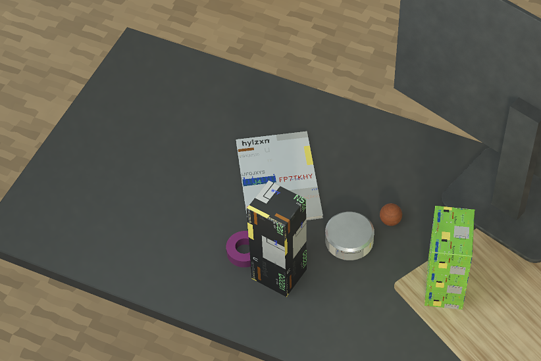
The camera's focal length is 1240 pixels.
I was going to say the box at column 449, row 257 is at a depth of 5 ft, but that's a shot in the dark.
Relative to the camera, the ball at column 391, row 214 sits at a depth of 7.1 ft.
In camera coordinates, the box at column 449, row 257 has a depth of 6.5 ft.
